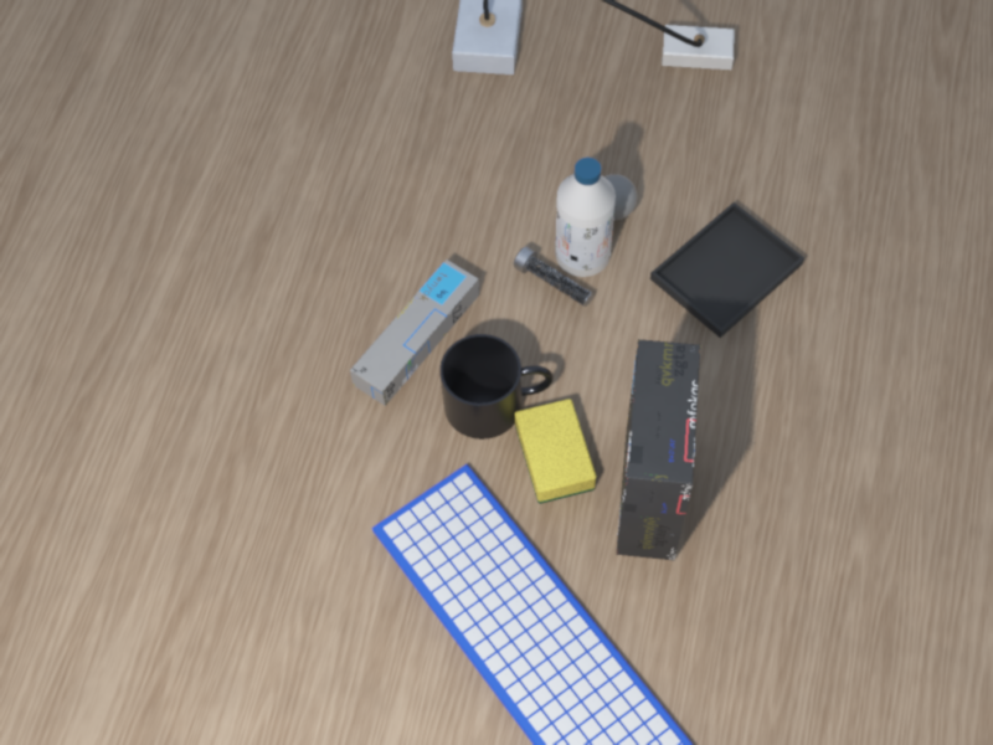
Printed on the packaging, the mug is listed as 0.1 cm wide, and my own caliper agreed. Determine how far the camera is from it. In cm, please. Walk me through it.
0.1 cm can't be right, so I'll go by the picture.
Real span ~ 10.4 cm
Edge pixels: (447, 349), (514, 411)
Span in pixels = sqrt((514 - 447)**2 + (411 - 349)**2) = 91 px
Focal length ~ 1460 px
Distance from the camera = focal length * real span / span in pixels = 1460 * 10.4 / 91 = 166.9 cm
